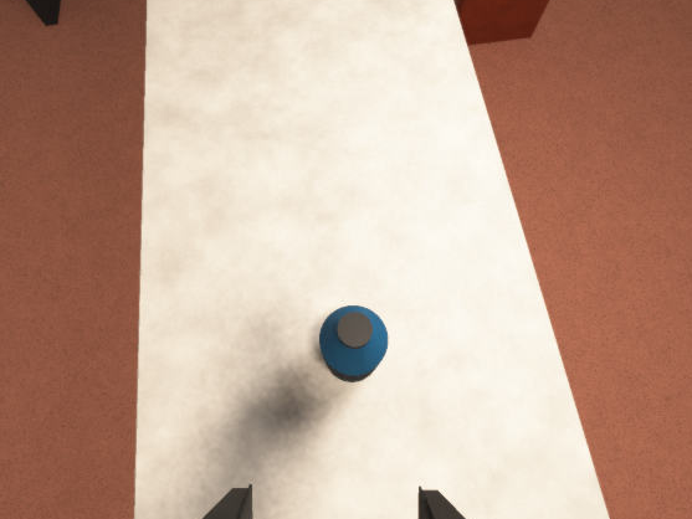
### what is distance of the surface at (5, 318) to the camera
Approximately 136 centimetres

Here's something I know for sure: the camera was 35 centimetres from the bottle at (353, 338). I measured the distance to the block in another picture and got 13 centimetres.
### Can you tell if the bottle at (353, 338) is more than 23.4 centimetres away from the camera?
Yep

